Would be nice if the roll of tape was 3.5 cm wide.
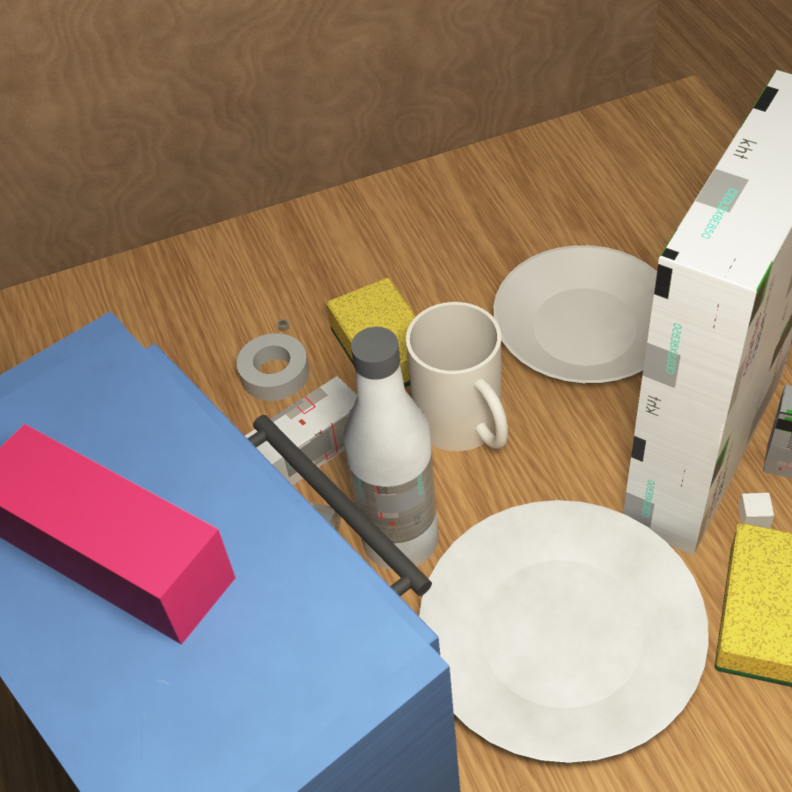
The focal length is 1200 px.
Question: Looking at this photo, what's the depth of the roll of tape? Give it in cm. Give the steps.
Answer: True size ≈ 5.8 cm
Endpoints: (240, 375), (306, 358)
Apparent size = √((306 - 240)² + (375 - 358)²) = 68 px
Depth = focal length × true size / apparent size = 1200 × 5.8 / 68 = 102.4 cm
